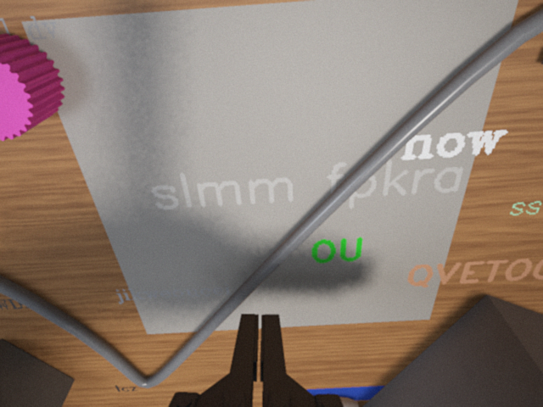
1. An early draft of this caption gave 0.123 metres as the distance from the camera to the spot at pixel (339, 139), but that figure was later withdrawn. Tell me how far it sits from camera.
0.125 metres
